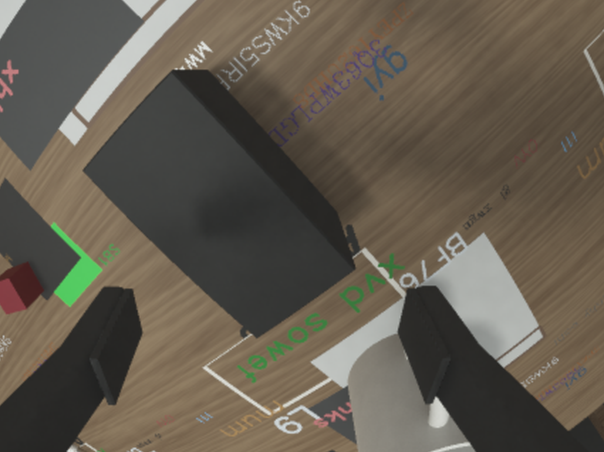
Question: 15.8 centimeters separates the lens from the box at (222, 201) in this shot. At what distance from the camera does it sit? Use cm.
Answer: 15.8 centimeters

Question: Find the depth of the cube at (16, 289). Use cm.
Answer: 22.9 centimeters

